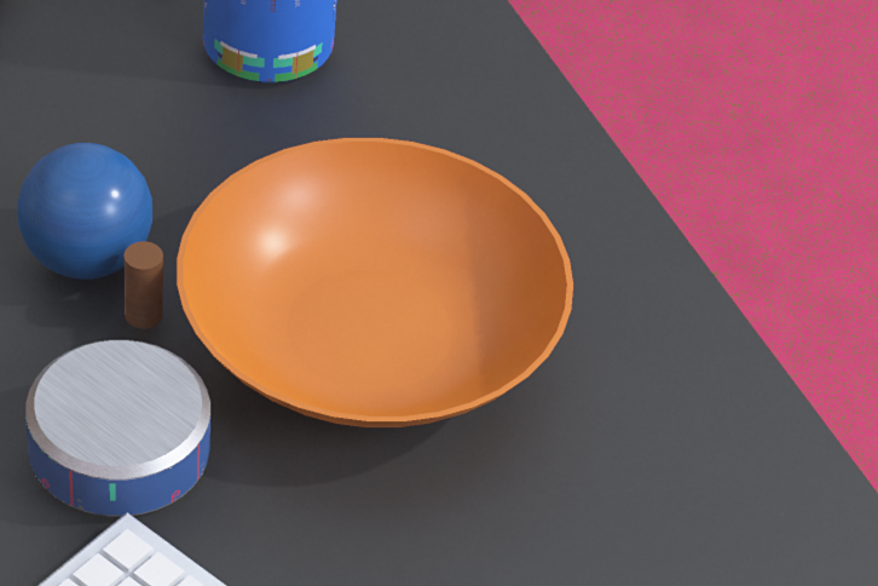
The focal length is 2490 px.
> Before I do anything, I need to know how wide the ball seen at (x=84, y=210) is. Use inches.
2.4 in
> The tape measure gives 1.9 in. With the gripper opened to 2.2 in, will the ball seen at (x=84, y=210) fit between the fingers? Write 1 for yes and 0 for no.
1
